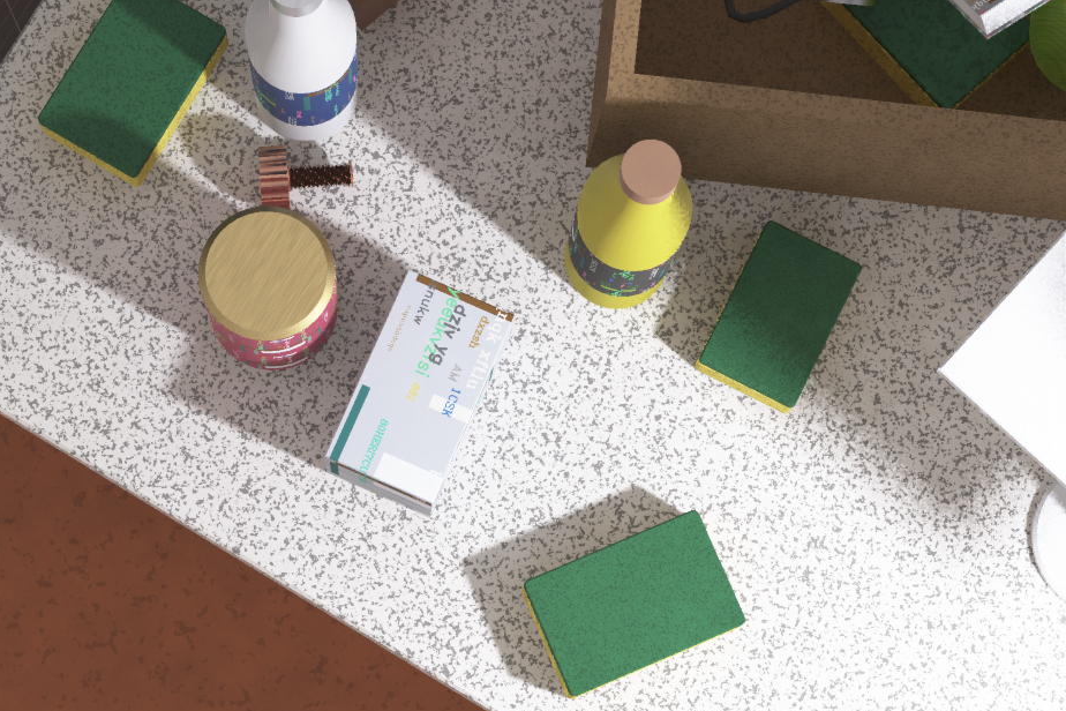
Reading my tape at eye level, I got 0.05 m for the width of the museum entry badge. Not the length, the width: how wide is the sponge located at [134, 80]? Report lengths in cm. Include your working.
Depth ~ 172.0 cm
Opposite edges: (82, 47), (186, 112)
Span in the image = sqrt((186 - 82)**2 + (112 - 47)**2) = 123 px
Focal length ~ 3000 px
Actual span = depth * span in the image / focal length = 172.0 * 123 / 3000 = 7.1 cm
